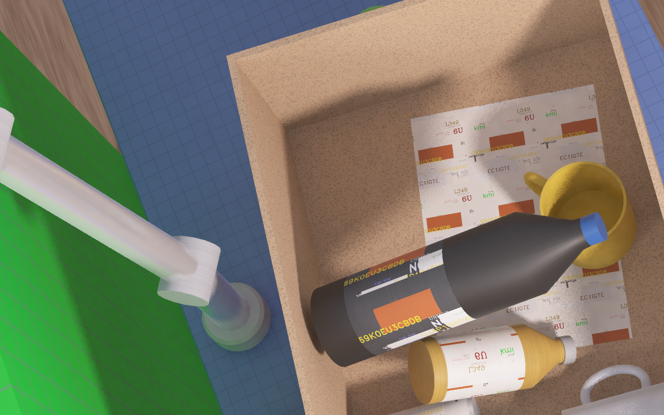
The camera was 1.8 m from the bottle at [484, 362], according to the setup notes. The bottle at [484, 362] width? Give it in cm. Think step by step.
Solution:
Depth ≈ 180.0 cm (from the question)
Edge pixels: (487, 328), (497, 392)
Apparent span = sqrt((497 - 487)^2 + (392 - 328)^2) = 65 px
Focal length ≈ 2220 px
Real span = depth * apparent span / focal length = 180.0 * 65 / 2220 = 5.3 cm
